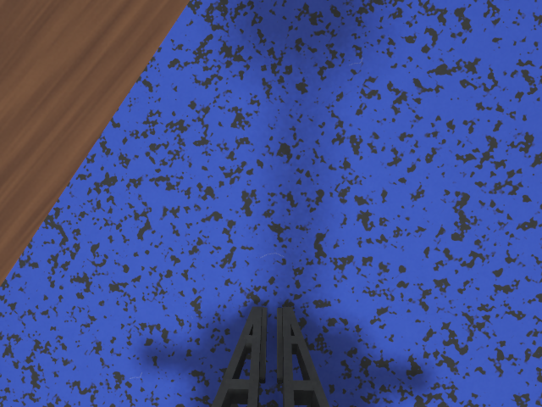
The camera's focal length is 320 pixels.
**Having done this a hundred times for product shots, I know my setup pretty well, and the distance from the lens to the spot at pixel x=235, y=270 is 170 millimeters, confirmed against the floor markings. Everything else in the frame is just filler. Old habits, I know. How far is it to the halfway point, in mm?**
It works out to 85 millimeters.

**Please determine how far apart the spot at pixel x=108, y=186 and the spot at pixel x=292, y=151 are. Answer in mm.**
I get 102 millimeters.

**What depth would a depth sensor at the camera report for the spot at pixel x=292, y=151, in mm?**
The depth is 167 millimeters.

